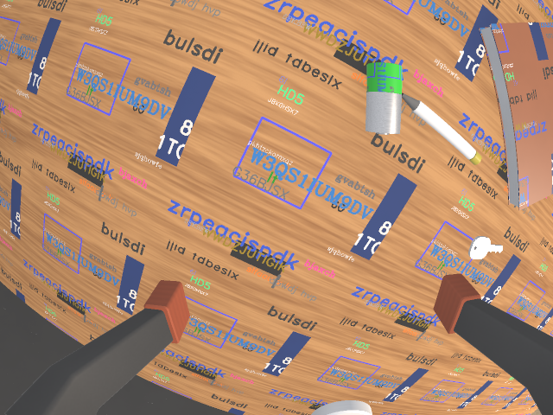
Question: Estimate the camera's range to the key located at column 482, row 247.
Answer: About 229 millimetres

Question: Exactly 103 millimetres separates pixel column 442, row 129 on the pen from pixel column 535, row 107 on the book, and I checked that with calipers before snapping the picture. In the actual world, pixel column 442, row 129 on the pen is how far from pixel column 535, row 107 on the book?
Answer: 103 millimetres

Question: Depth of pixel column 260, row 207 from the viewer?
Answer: About 217 millimetres

